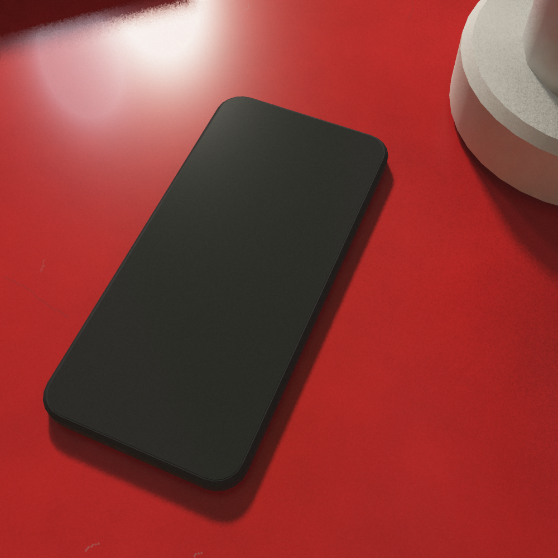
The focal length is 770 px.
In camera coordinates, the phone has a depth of 28.7 cm.
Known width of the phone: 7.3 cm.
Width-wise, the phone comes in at 7.3 cm.
